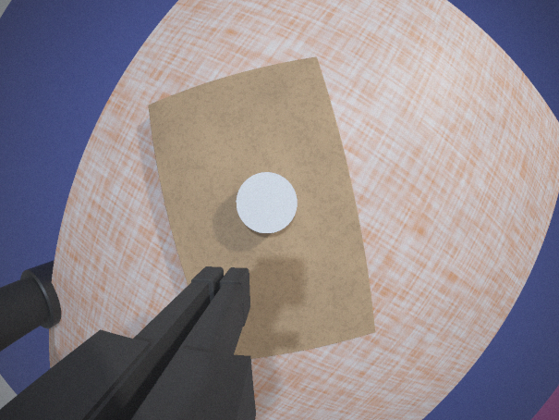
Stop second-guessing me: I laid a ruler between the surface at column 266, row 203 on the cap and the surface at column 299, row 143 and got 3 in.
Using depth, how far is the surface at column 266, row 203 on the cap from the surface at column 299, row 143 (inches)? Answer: 3
